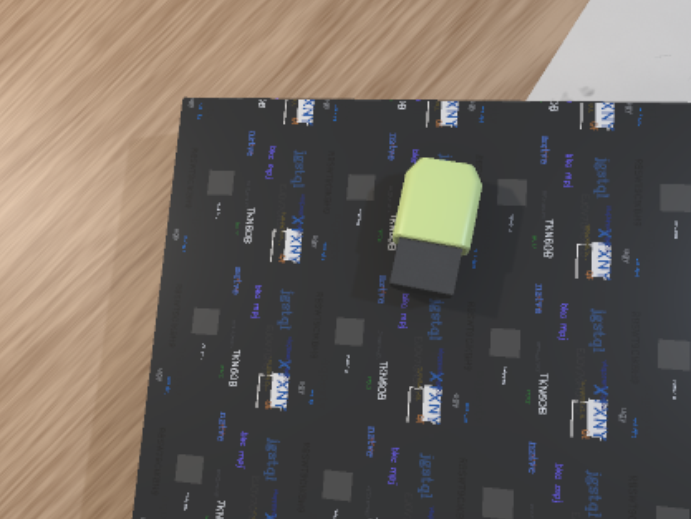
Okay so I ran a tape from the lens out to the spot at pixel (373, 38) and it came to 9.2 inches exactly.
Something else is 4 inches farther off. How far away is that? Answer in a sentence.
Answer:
Going by the figure you gave, it's 13.2 inches.
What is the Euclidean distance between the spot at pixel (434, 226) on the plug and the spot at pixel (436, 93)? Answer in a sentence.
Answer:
The vector from the spot at pixel (434, 226) on the plug to the spot at pixel (436, 93) has a length of 2.8 inches.
